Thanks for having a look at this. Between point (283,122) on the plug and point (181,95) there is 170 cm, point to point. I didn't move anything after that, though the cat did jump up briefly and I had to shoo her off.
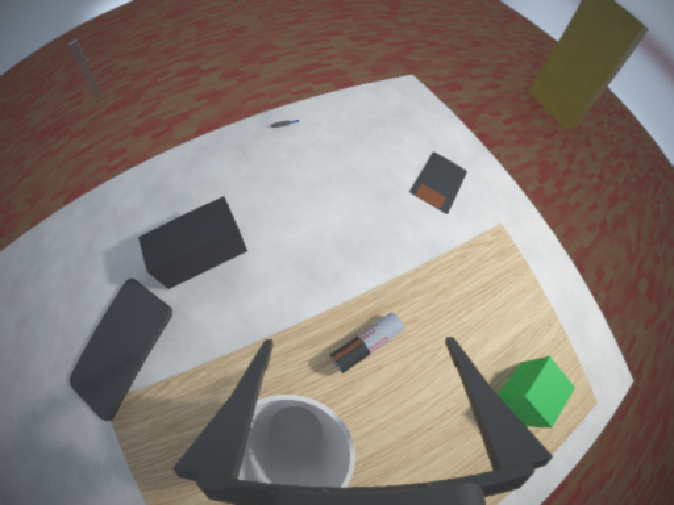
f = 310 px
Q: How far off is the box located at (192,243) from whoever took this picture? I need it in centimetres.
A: Depth: 25.9 cm.
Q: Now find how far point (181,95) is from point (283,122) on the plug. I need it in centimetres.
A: The answer is 170 cm.
